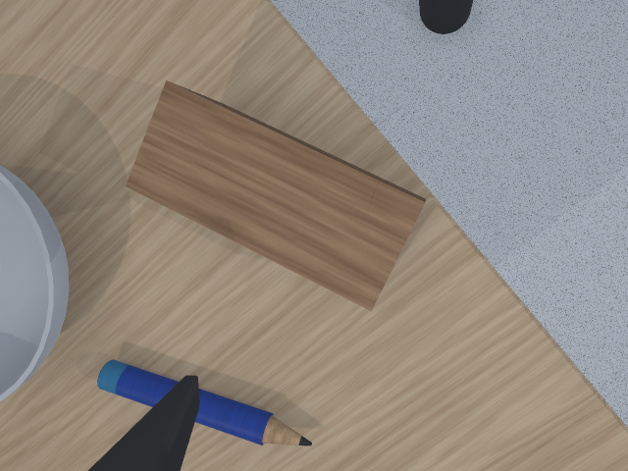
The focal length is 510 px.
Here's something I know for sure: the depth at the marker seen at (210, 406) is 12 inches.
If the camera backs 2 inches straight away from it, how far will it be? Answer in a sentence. That would be 14 inches.
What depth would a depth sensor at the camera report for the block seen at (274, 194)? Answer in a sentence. It's 9.2 inches away.
